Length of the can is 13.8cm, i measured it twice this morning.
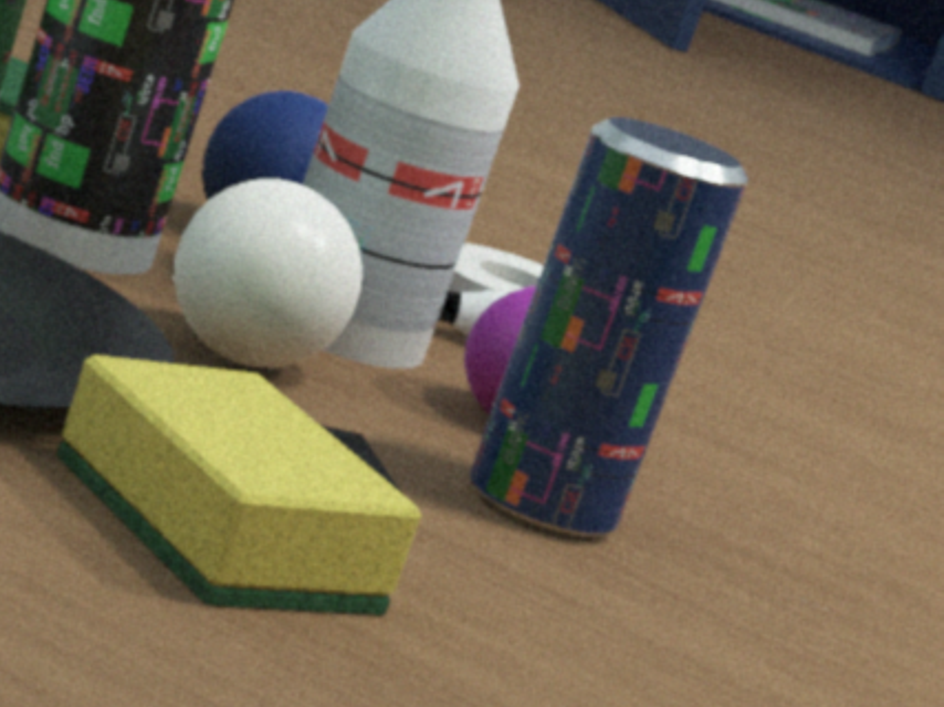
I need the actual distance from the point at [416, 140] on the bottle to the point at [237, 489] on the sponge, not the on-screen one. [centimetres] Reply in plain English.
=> Taking depth into account, the point at [416, 140] on the bottle and the point at [237, 489] on the sponge are 28.6cm apart.
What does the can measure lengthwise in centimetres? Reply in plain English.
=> The longest visible dimension of the can is 13.8cm.
